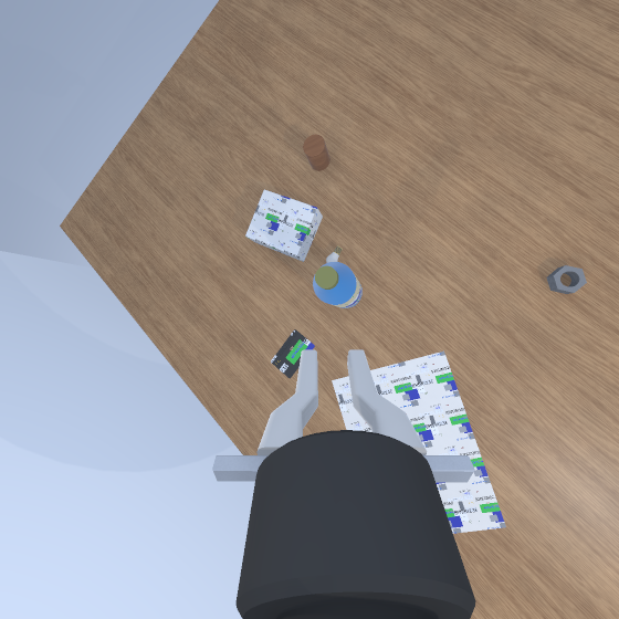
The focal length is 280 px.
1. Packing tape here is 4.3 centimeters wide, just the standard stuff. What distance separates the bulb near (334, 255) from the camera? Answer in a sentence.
The range from the camera to the bulb near (334, 255) is 53.9 centimeters.
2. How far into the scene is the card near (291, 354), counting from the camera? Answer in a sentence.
The card near (291, 354) has a depth from the camera of 57.3 centimeters.
